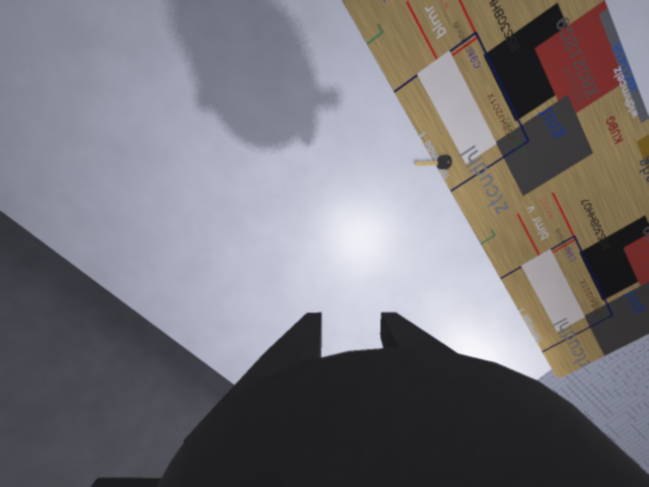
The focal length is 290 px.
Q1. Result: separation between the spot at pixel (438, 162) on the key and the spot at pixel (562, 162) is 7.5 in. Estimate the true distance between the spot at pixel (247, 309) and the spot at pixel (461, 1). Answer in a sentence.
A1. The spot at pixel (247, 309) and the spot at pixel (461, 1) are 22.2 in apart.

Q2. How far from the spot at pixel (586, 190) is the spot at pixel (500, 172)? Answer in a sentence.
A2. The distance from the spot at pixel (500, 172) to the spot at pixel (586, 190) is 5.6 in.

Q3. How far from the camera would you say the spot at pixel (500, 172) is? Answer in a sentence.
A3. In camera coordinates, the spot at pixel (500, 172) has a depth of 17.5 in.

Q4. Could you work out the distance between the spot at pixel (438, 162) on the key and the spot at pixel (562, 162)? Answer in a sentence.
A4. In the real scene, the spot at pixel (438, 162) on the key and the spot at pixel (562, 162) are separated by 7.5 in, point to point.

